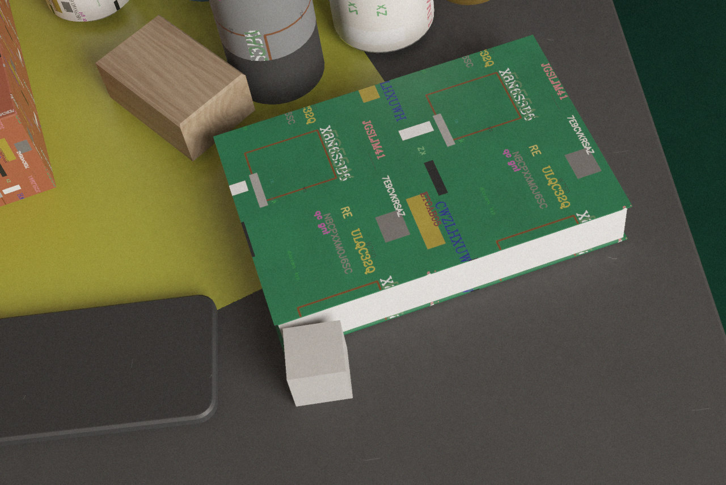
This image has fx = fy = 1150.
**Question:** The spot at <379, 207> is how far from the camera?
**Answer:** 631 millimeters.

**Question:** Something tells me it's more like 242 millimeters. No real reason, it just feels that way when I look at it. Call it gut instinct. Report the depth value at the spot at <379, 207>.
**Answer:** 631 millimeters.

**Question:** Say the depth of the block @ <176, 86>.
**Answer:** 693 millimeters.

